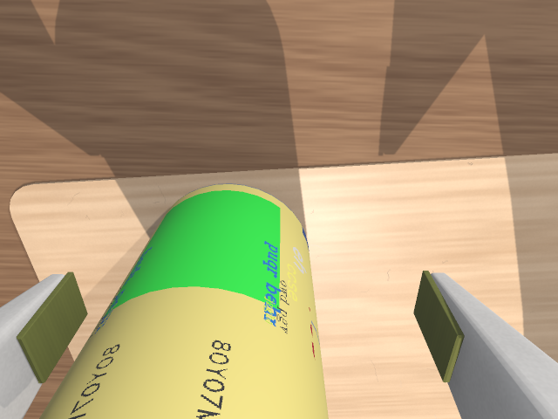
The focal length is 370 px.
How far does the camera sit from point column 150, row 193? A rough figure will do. 15 cm.
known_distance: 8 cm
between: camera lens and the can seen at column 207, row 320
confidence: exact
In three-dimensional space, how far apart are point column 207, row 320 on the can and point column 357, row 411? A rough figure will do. 18 cm
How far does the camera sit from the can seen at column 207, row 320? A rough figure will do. 8 cm from the camera.
